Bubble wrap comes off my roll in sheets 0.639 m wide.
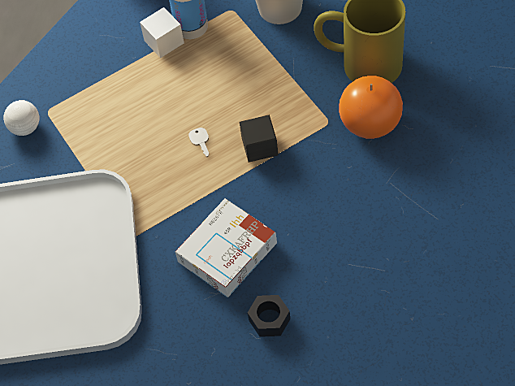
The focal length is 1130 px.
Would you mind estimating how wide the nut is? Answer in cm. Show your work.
Depth ≈ 118.3 cm
Opposite edges: (248, 316), (289, 314)
Size in pixels = √((289 − 248)² + (316 − 314)²) = 41 px
Actual size = depth × size in pixels ÷ focal length = 118.3 × 41 ÷ 1130 = 4.3 cm
